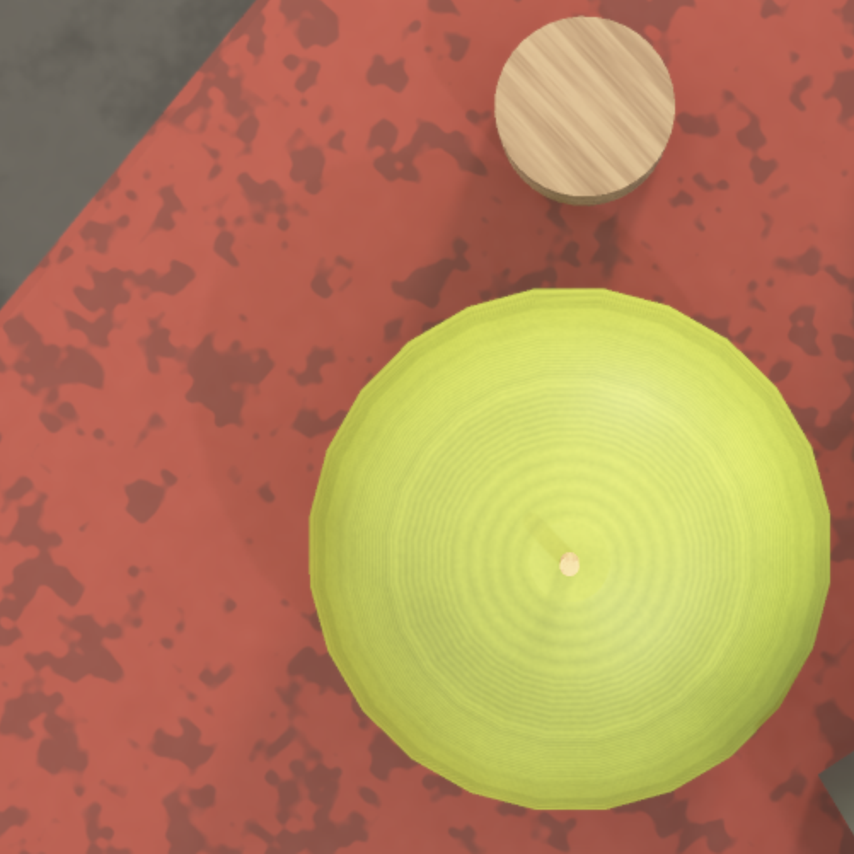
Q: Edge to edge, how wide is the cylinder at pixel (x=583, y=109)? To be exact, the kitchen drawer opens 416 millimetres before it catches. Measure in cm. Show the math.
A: Depth: about 45.8 cm
Edge pixels: (495, 111), (674, 111)
Size in the image = 674 - 495 = 179 px
Focal length: about 3110 px
Actual size = depth * size in the image / focal length = 45.8 * 179 / 3110 = 2.6 cm
